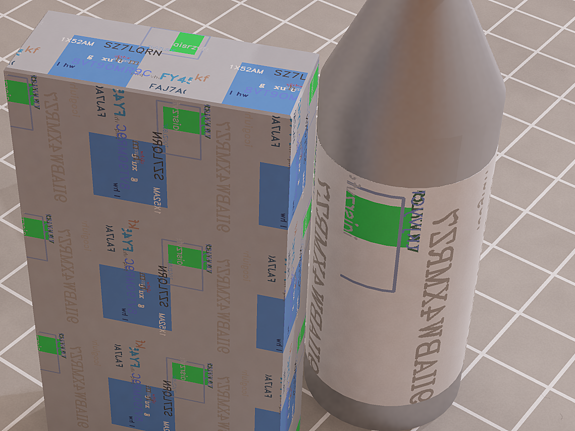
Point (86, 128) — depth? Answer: 42.8 centimeters
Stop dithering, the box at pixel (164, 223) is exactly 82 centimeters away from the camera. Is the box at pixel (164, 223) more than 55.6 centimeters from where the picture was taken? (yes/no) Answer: yes
